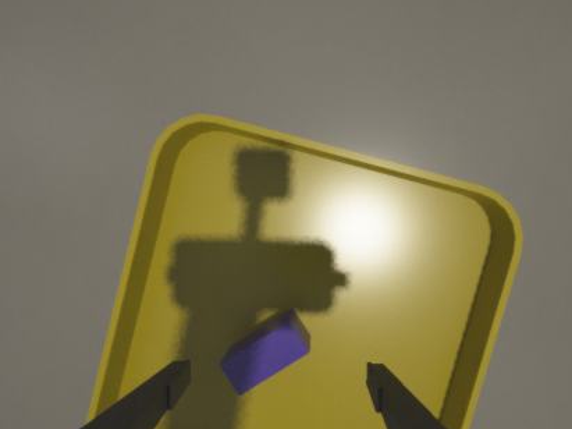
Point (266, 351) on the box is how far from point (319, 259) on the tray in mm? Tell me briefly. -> Looks like 83 millimetres.
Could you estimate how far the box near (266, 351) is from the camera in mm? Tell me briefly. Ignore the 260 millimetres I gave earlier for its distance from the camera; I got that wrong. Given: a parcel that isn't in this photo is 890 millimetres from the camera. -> It's roughly 277 millimetres from the lens.
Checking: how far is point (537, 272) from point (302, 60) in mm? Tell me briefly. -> Around 260 millimetres.
